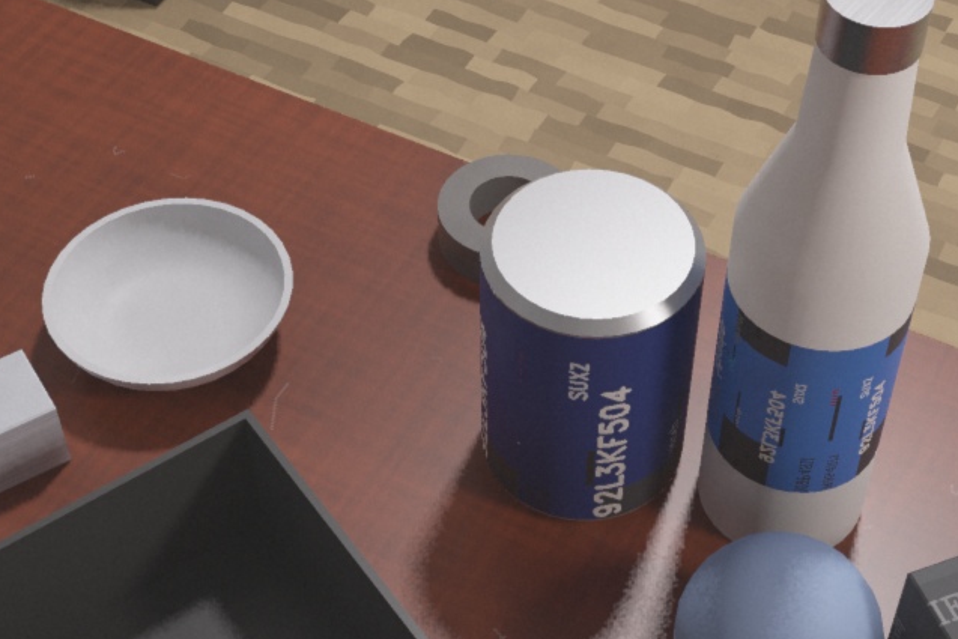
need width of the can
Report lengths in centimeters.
Roughly 7.2 cm.

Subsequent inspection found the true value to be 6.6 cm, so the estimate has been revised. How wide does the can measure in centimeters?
That's given as 6.6 cm.

